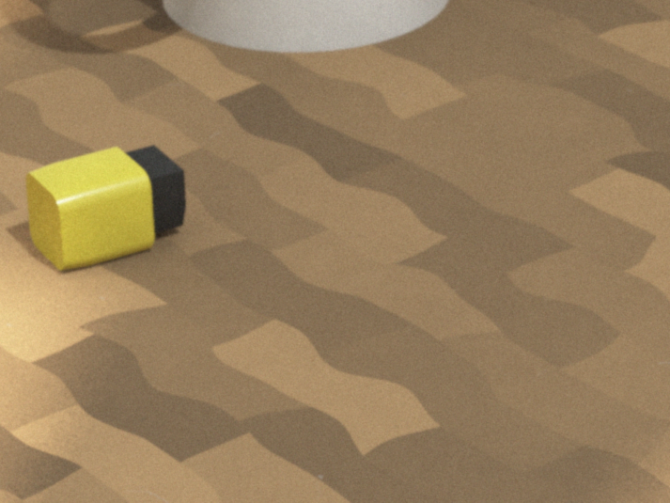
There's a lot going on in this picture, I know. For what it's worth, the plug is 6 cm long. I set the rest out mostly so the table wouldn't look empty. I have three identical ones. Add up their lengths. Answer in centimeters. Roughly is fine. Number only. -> 18
